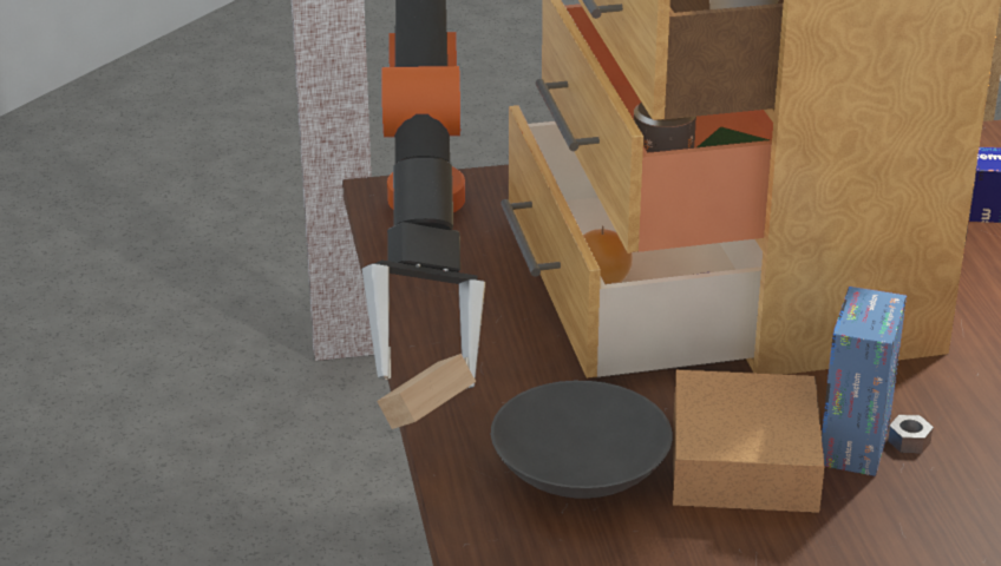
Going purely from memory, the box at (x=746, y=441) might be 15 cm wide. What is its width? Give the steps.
Depth ≈ 190.1 cm
Opposite edges: (675, 437), (822, 444)
Size in pixels = √((822 − 675)² + (444 − 437)²) = 147 px
Focal length ≈ 1910 px
Real size = depth × size in pixels ÷ focal length = 190.1 × 147 ÷ 1910 = 14.6 cm
